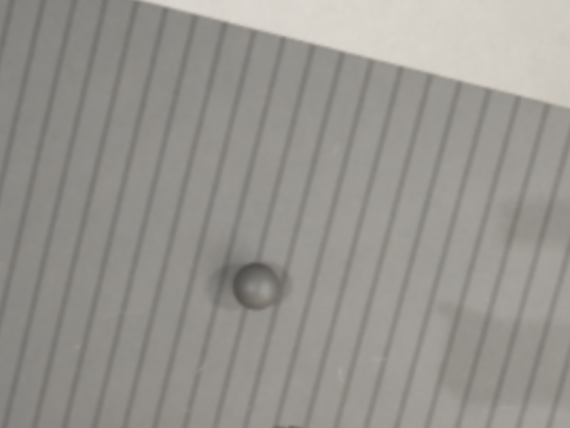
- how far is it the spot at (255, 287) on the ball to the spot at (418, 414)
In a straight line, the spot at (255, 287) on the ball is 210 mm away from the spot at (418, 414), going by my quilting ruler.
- 210 mm
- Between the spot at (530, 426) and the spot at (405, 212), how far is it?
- 238 mm
